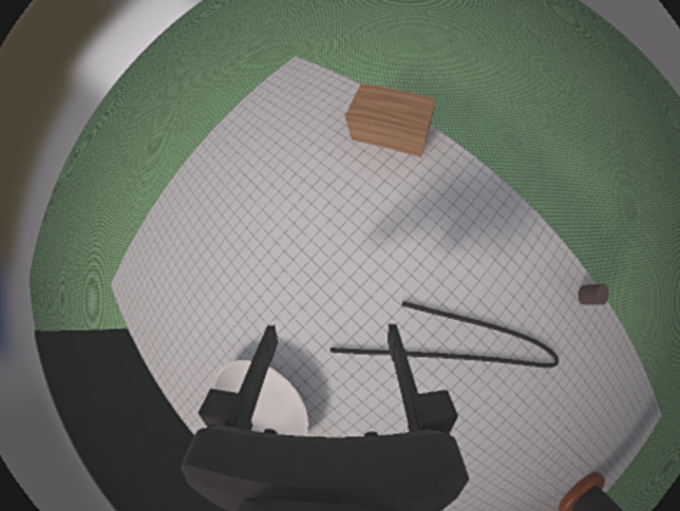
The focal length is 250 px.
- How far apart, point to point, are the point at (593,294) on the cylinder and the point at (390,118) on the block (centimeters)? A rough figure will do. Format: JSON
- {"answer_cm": 28}
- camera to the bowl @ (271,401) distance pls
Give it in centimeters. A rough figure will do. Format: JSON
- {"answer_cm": 24}
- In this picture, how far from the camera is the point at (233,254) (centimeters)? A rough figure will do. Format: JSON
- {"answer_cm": 28}
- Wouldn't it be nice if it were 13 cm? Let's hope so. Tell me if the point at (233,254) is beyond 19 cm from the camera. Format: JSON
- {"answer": true}
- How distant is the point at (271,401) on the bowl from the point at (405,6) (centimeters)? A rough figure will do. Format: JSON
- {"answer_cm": 213}
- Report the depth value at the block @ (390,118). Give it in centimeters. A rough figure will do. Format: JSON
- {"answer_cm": 21}
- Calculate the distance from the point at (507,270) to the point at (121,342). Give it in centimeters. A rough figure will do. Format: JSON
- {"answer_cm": 72}
